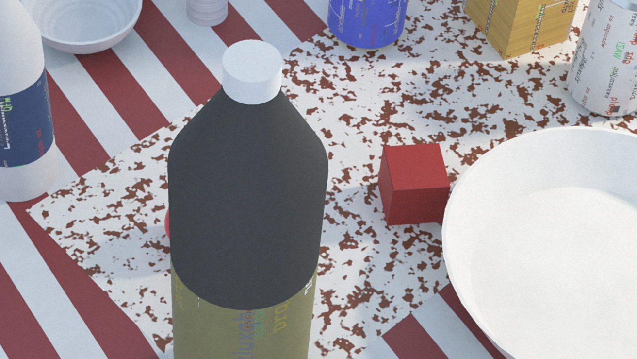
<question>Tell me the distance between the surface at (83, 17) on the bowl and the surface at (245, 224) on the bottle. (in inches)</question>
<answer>18.8 inches.</answer>
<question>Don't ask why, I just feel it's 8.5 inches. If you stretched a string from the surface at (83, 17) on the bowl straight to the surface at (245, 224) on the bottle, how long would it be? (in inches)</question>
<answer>18.8 inches.</answer>
